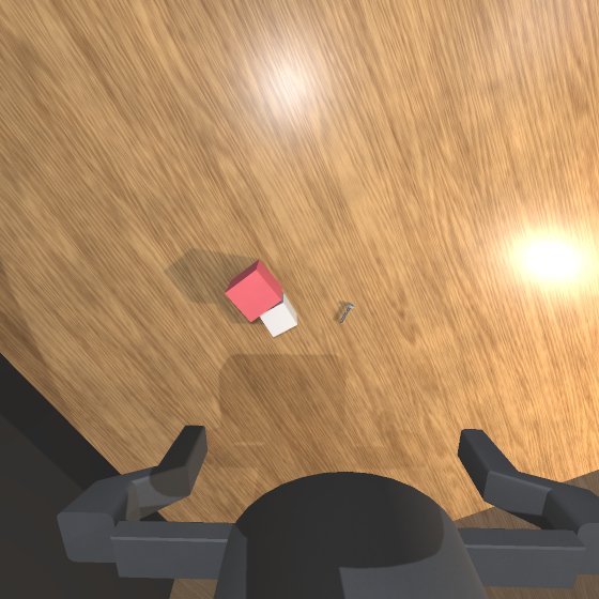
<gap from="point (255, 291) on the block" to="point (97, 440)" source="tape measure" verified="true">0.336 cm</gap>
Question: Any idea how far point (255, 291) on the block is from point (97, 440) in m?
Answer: Roughly 0.336 m. The 0.336 cm figure must have the wrong number or unit.

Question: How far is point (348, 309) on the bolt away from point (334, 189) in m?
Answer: 0.138 m

